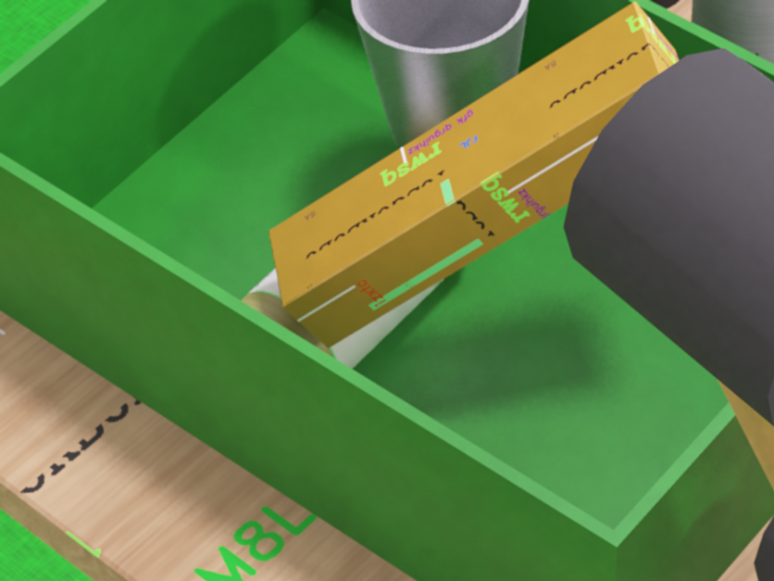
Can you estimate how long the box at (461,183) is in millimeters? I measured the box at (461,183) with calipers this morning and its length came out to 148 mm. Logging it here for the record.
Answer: The overall length of the box at (461,183) works out to 148 mm.
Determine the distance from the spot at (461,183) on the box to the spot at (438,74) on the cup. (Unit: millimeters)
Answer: Going straight from the spot at (461,183) on the box to the spot at (438,74) on the cup covers 67 mm.
